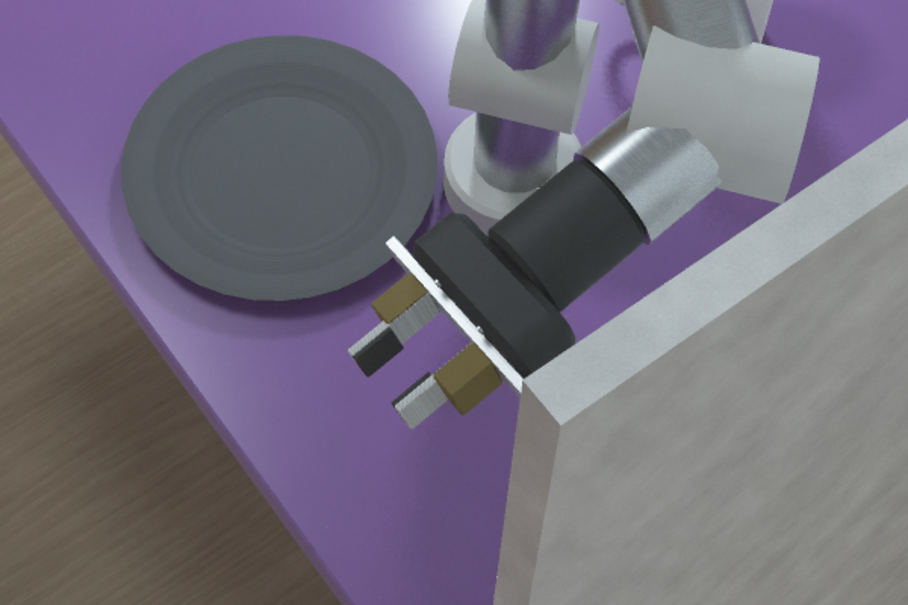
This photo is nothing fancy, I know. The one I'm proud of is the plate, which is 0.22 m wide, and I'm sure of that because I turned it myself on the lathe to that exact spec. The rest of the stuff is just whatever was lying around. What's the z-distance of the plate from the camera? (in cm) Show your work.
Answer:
Physical size ≈ 22.0 cm (as stated)
Opposite edges: (121, 167), (436, 167)
Size in the image = 436 - 121 = 315 px
Focal length ≈ 1780 px
Depth = focal length * physical size / size in the image = 1780 * 22.0 / 315 = 124.3 cm
